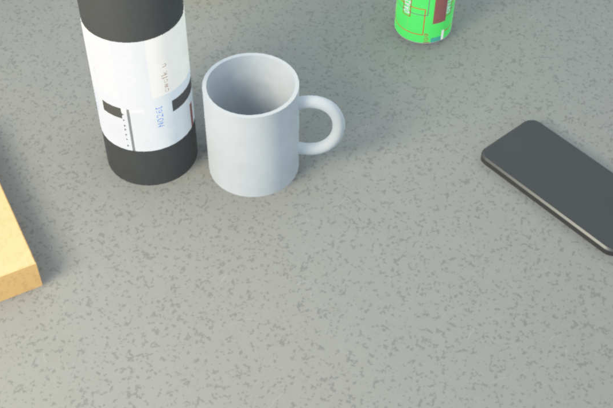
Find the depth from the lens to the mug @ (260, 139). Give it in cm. 79.5 centimeters.
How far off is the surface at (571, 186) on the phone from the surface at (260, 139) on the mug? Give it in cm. 25.5 centimeters.
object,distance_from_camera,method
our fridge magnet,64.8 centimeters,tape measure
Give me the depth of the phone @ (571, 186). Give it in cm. 84.2 centimeters.
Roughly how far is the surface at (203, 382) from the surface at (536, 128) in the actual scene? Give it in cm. 36.4 centimeters.
